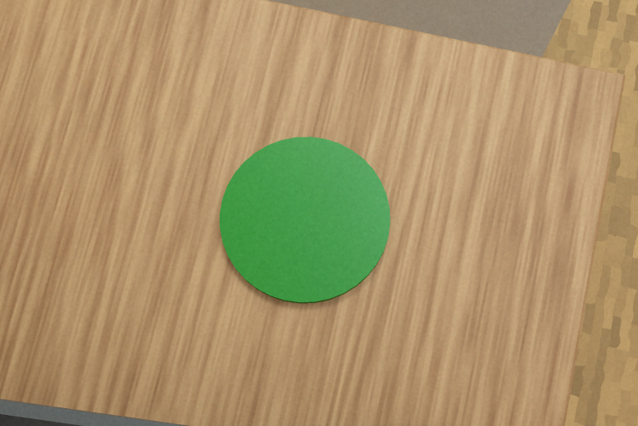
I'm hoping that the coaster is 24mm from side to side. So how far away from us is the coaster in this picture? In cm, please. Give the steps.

Actual span ≈ 9.2 cm
Opposite edges: (220, 224), (389, 215)
Span in pixels = √((389 − 220)² + (224 − 215)²) = 169 px
Focal length ≈ 840 px
Distance from the camera = focal length × actual span ÷ span in pixels = 840 × 9.2 ÷ 169 = 45.7 cm
